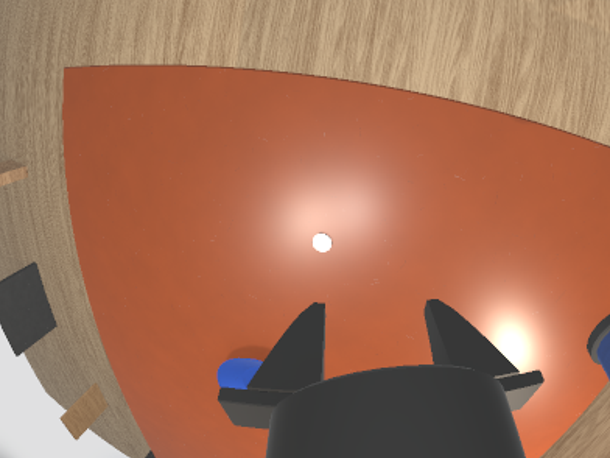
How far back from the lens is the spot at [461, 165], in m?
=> Around 0.295 m.
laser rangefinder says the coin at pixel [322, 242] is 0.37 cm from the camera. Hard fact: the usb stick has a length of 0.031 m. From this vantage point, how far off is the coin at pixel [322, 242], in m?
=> 0.37 cm can't be right. It looks like about 0.37 m.
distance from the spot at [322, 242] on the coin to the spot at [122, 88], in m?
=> Around 0.346 m.
